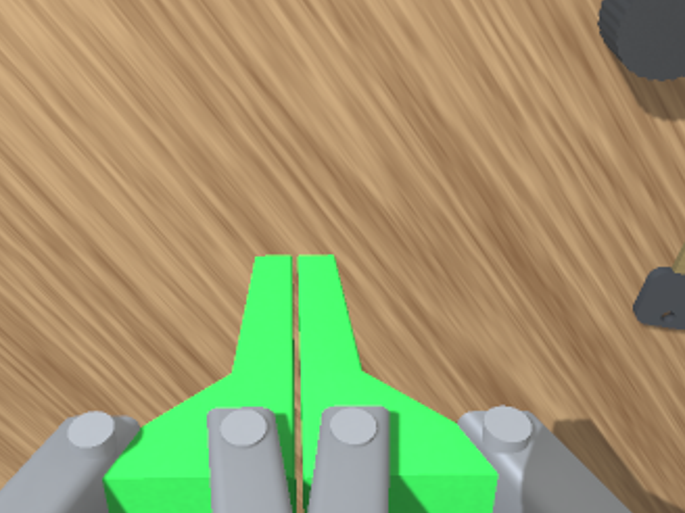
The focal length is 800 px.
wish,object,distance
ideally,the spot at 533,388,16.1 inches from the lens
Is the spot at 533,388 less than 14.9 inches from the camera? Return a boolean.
True
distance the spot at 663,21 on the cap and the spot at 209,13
About 4.1 inches apart.
